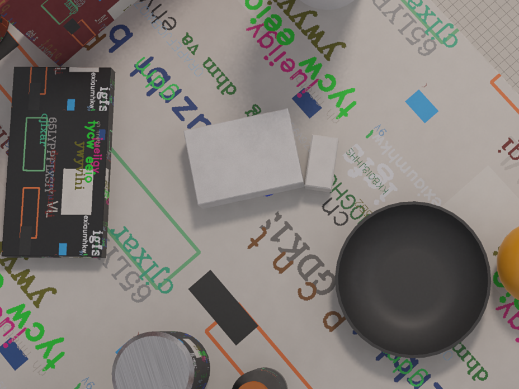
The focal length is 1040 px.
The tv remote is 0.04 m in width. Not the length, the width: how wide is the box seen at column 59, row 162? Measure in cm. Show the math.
Depth: about 104.6 cm
Edges: (7, 160), (110, 165)
Apparent size = sqrt((110 - 7)^2 + (165 - 160)^2) = 103 px
Real size = depth * apparent size / focal length = 104.6 * 103 / 1040 = 10.4 cm
